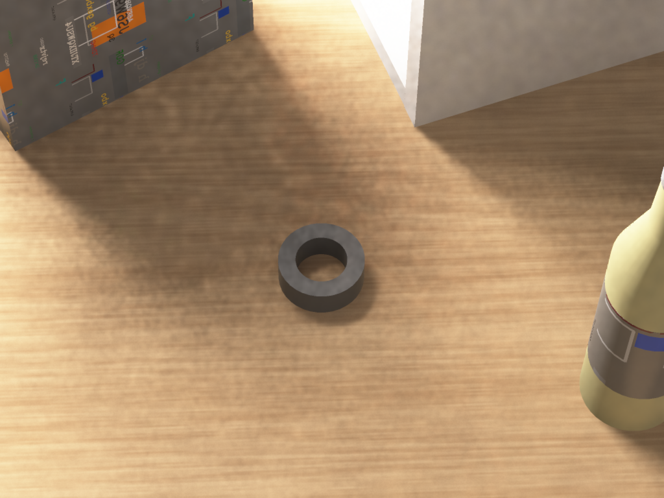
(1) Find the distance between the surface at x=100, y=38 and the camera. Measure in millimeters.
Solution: 1151 mm
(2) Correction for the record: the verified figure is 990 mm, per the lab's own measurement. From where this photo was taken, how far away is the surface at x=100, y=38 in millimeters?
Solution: 990 mm
